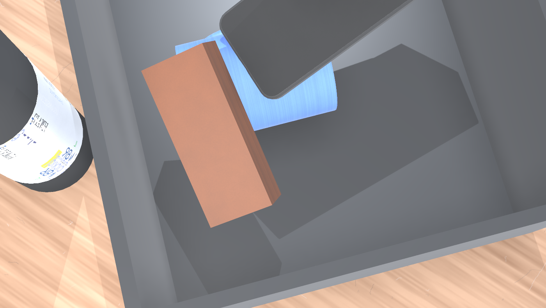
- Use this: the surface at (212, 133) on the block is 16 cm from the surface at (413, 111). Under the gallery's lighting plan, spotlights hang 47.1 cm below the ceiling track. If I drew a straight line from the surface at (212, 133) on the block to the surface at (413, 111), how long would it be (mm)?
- 160 mm.
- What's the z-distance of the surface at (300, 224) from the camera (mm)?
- 484 mm.
